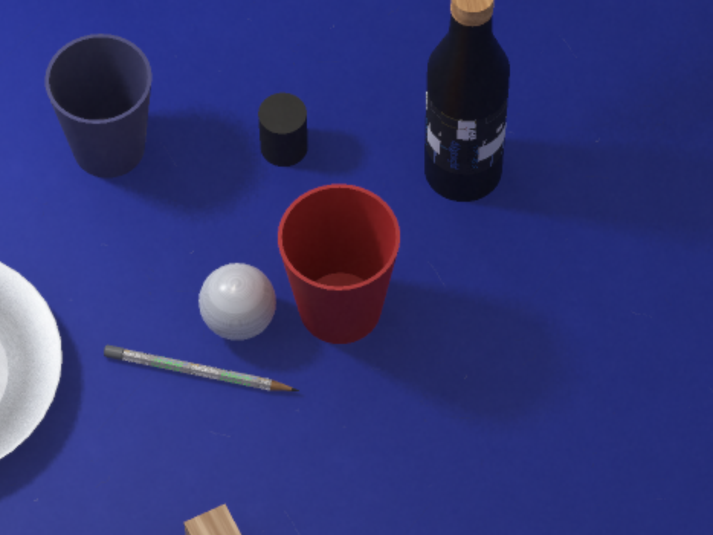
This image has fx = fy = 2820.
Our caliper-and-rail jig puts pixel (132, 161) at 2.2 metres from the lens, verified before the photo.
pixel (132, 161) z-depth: 2.2 metres
